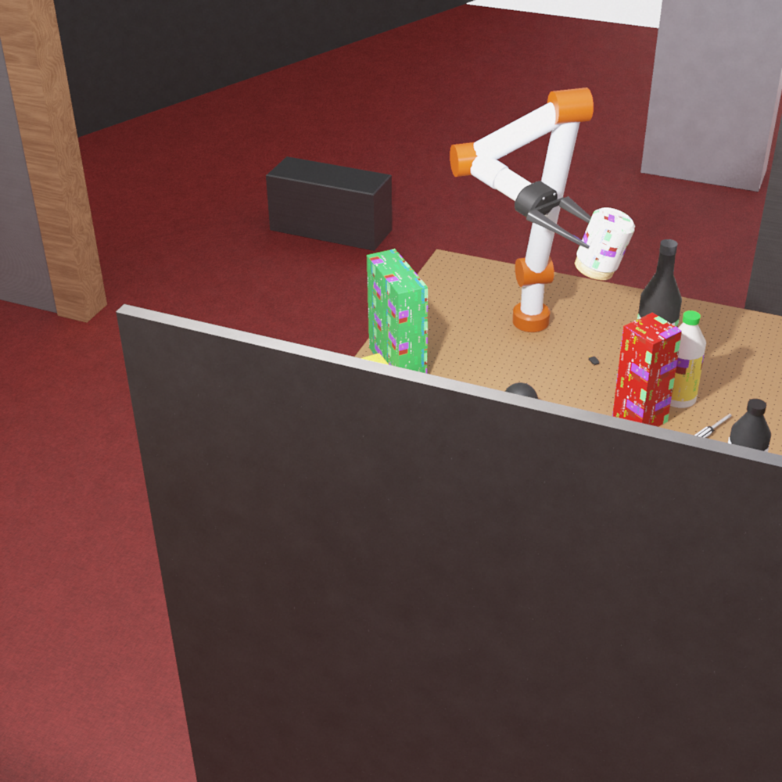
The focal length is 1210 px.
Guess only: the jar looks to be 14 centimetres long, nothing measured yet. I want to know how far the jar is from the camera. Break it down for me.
True size ≈ 12.0 cm
Edges: (589, 277), (618, 211)
Size in the image = √((618 - 589)² + (277 - 211)²) = 72 px
Depth = focal length · true size / size in the image = 1210 · 12.0 / 72 = 201.7 cm
